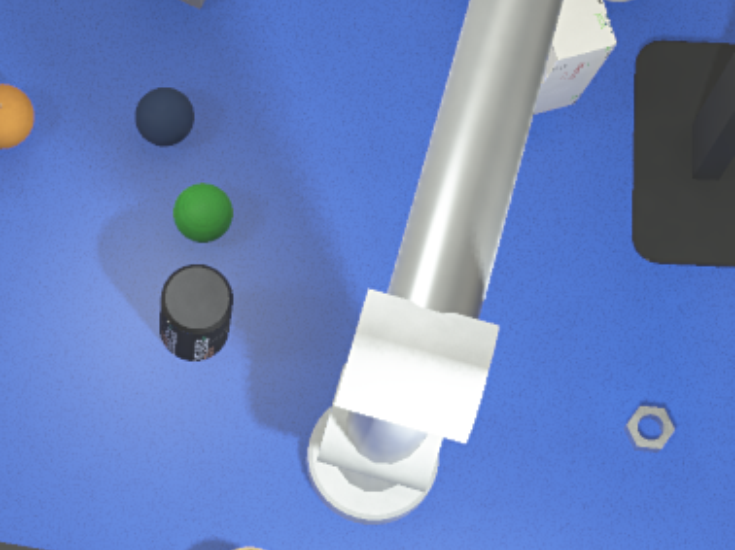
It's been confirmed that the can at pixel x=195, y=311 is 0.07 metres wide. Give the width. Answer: 0.07 metres
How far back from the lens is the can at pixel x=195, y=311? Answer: 3.3 metres
